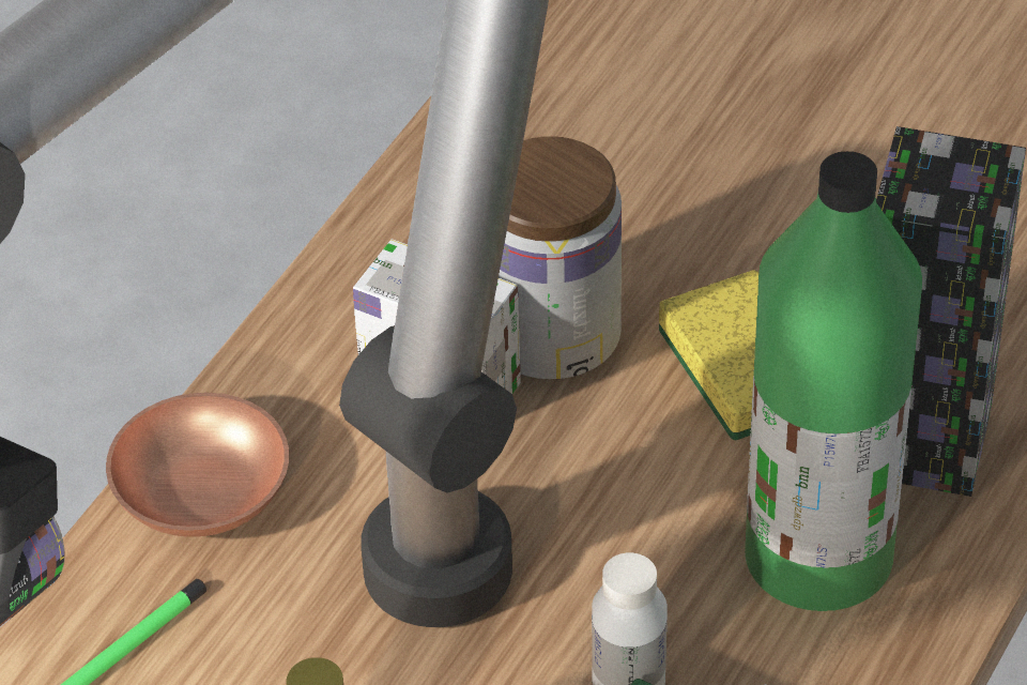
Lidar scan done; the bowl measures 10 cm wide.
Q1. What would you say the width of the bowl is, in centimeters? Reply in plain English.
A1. The answer is 10 cm.

